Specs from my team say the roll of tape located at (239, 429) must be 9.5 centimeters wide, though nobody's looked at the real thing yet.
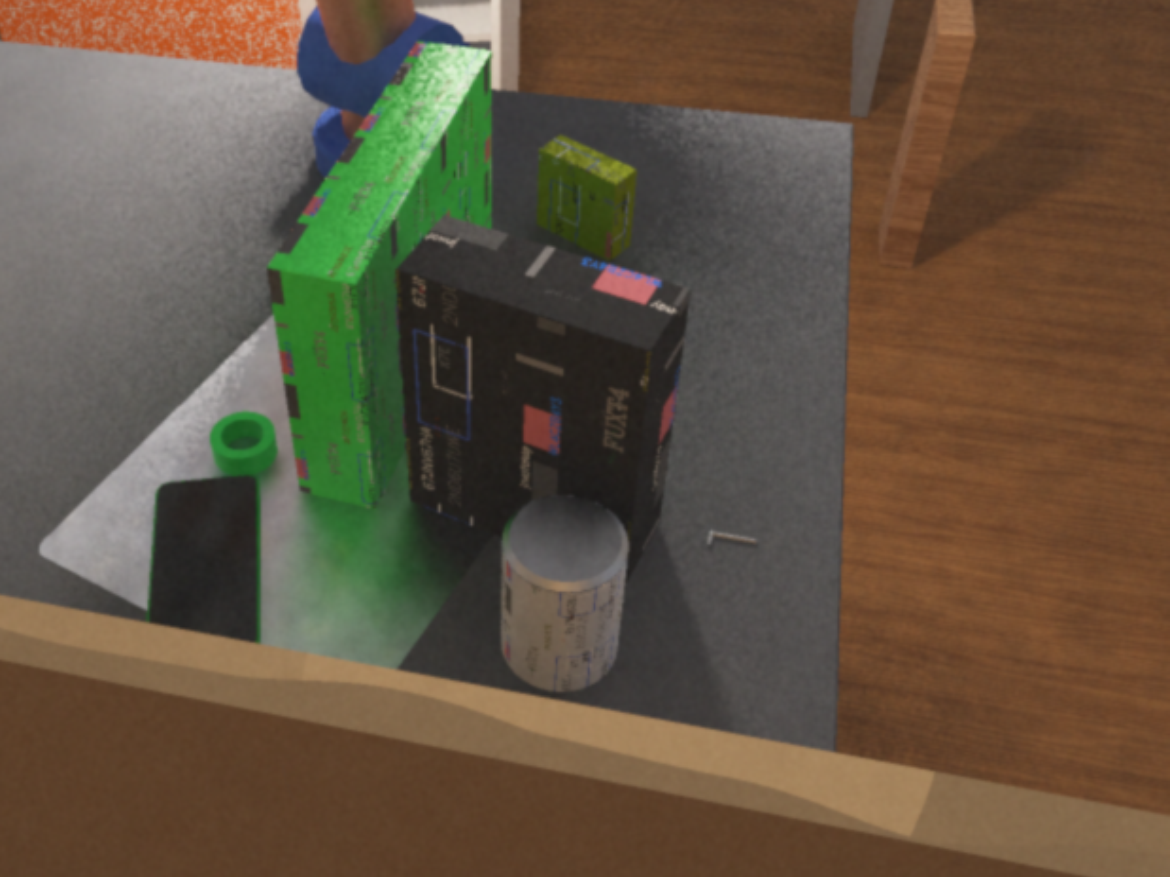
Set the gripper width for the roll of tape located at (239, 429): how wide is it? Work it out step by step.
Depth: about 98.1 cm
Opposite edges: (212, 446), (274, 440)
Size in pixels = sqrt((274 - 212)^2 + (446 - 440)^2) = 62 px
Focal length: about 1340 px
True size = depth * size in pixels / focal length = 98.1 * 62 / 1340 = 4.5 cm
